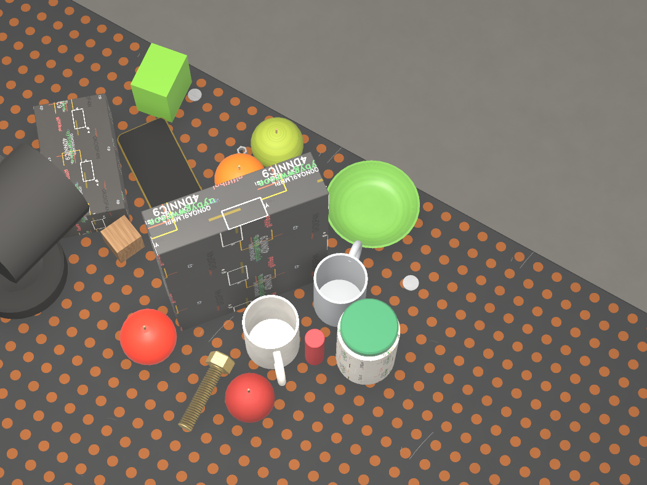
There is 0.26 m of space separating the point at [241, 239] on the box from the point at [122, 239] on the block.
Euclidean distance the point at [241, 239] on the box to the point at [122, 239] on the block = 0.26 m
